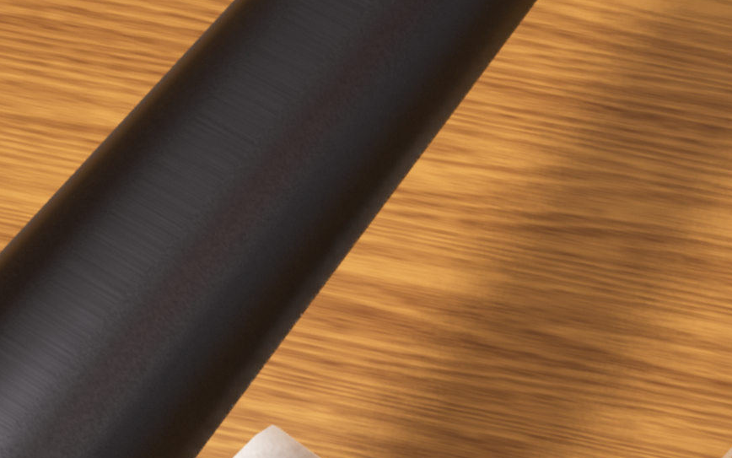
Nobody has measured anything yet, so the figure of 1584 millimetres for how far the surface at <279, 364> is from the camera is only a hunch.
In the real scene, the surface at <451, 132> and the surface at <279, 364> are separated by 166 millimetres, point to point.
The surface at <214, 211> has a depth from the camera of 250 millimetres.
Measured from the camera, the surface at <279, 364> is 759 millimetres away.
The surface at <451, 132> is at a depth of 815 millimetres.
